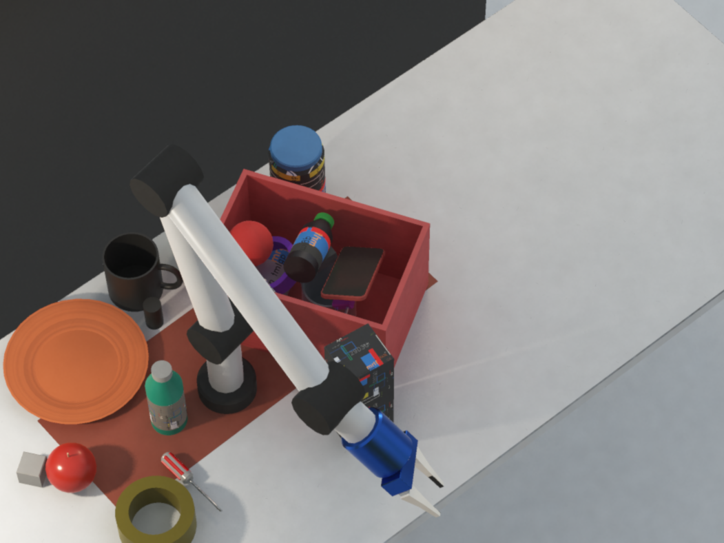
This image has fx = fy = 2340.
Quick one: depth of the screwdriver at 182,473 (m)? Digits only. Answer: 3.45
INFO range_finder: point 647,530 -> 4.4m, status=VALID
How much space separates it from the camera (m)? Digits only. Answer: 4.4
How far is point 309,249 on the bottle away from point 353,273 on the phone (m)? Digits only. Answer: 0.08
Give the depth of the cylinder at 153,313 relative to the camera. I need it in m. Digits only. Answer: 3.57
